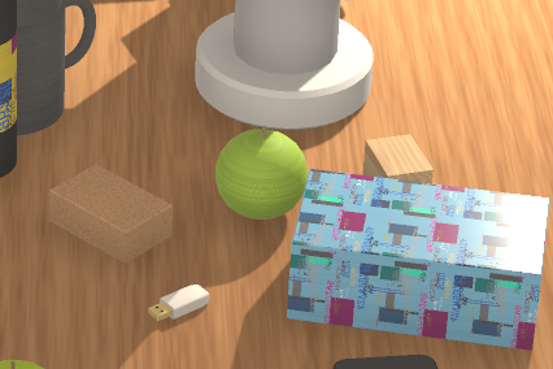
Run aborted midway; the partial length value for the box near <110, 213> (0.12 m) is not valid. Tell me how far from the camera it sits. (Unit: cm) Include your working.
Physical span ≈ 8.6 cm
Edges: (58, 185), (161, 241)
Apparent span = √((161 - 58)² + (241 - 185)²) = 117 px
Focal length ≈ 2690 px
Depth = focal length × physical span / apparent span = 2690 × 8.6 / 117 = 197.7 cm
